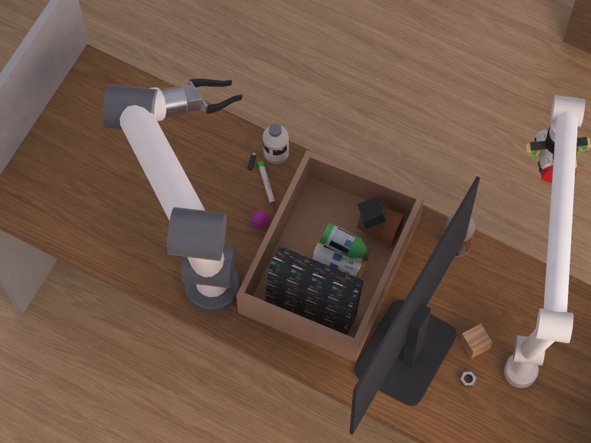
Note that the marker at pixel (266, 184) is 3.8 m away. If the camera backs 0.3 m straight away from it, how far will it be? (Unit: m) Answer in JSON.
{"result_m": 4.1}
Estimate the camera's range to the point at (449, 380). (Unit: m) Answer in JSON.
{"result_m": 3.6}
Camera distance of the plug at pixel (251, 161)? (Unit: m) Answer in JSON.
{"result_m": 3.8}
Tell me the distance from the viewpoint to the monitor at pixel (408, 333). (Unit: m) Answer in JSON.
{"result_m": 3.4}
